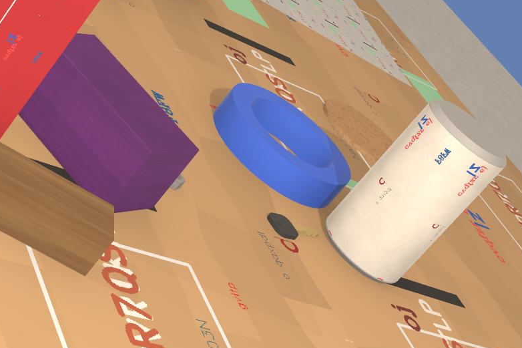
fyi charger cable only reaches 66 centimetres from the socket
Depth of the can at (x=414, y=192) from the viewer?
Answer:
about 79 centimetres
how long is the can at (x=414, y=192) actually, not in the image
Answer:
about 13 centimetres
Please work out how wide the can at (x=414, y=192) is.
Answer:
about 6 centimetres
